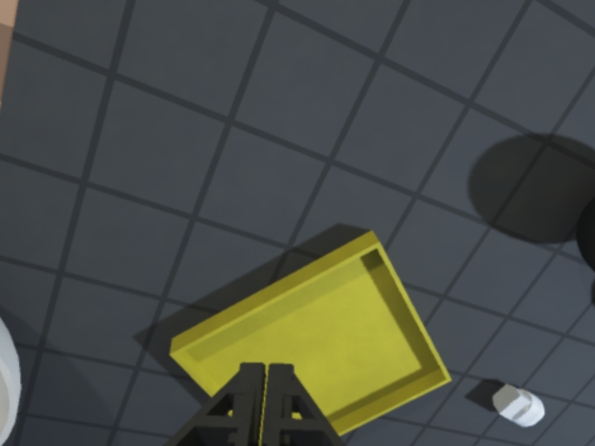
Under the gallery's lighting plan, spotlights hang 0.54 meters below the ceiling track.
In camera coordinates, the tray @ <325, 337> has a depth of 0.25 meters.
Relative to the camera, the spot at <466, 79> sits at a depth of 0.2 meters.
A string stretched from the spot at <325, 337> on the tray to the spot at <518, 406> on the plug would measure 0.15 meters.
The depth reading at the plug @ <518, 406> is 0.29 meters.
